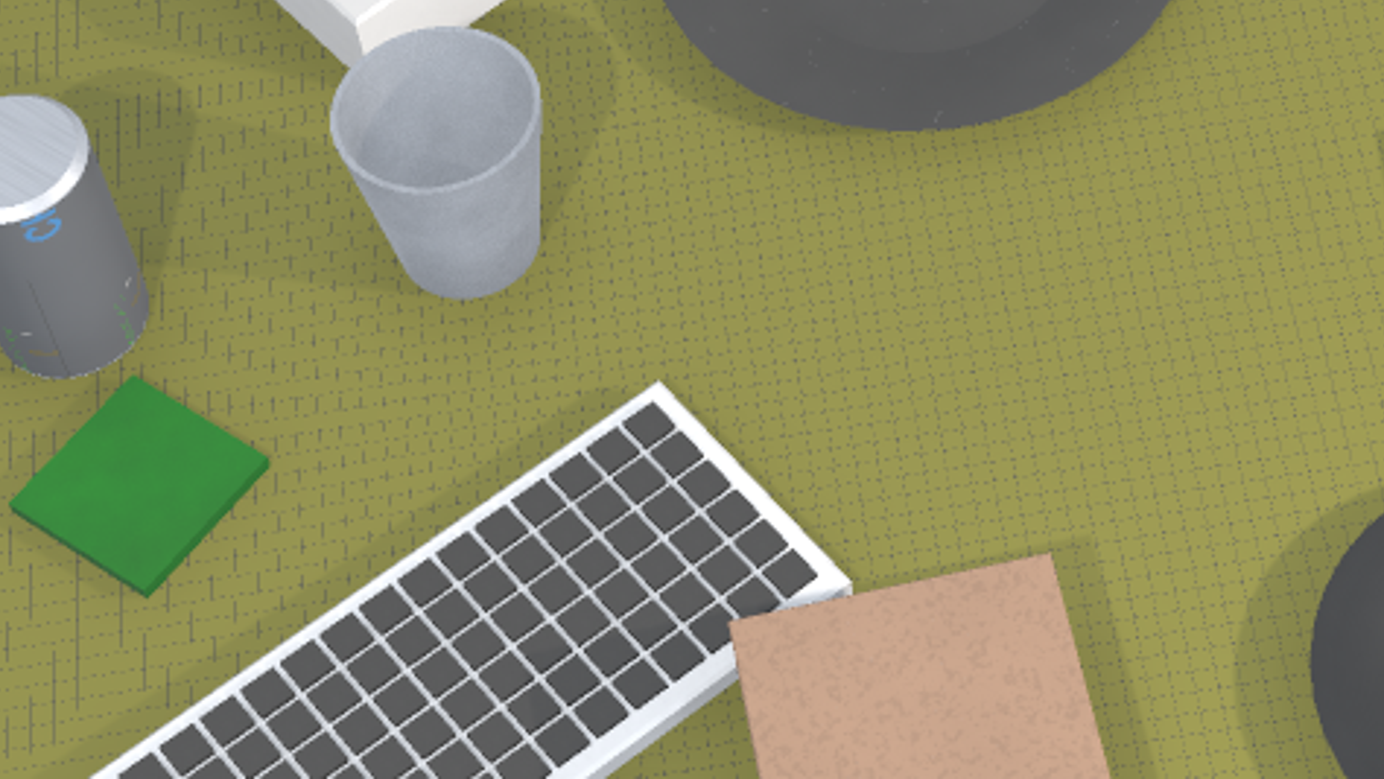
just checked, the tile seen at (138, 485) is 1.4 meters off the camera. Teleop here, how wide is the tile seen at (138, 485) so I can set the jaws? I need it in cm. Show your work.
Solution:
Depth: about 140.0 cm (from the question)
Opposite edges: (77, 551), (200, 418)
Apparent size = sqrt((200 - 77)^2 + (551 - 418)^2) = 181 px
Focal length: about 3710 px
Real size = depth * apparent size / focal length = 140.0 * 181 / 3710 = 6.8 cm
